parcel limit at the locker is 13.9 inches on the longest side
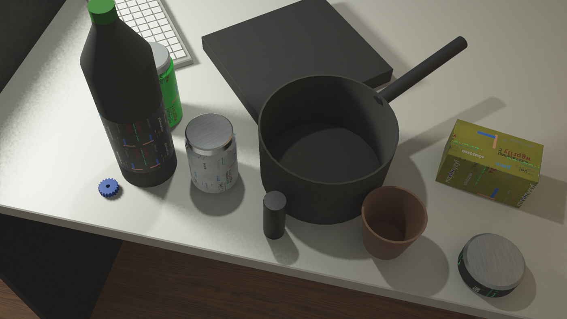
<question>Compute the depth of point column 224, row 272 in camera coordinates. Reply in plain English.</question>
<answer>Its depth is about 62.6 inches.</answer>
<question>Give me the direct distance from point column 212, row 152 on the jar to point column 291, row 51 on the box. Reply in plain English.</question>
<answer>About 12.3 inches.</answer>
